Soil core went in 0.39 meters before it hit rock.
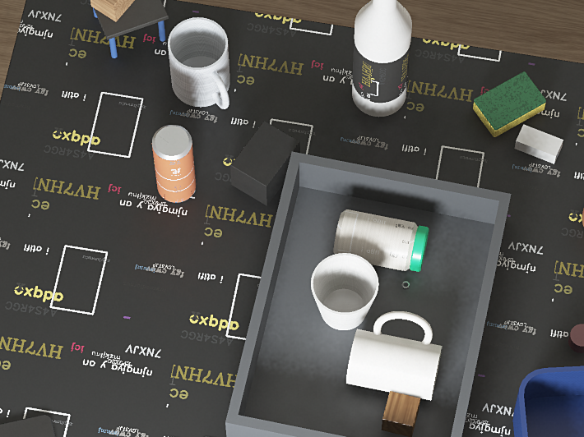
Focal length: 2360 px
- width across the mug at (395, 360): 0.11 meters
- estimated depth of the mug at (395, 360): 3.06 meters
